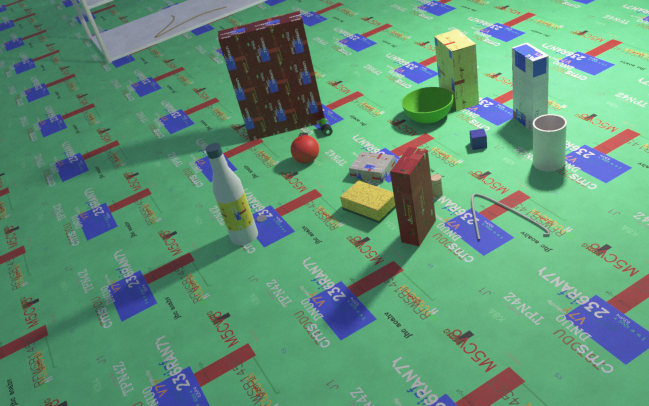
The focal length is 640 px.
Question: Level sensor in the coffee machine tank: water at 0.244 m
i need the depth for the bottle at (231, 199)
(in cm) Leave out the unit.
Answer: 128.4

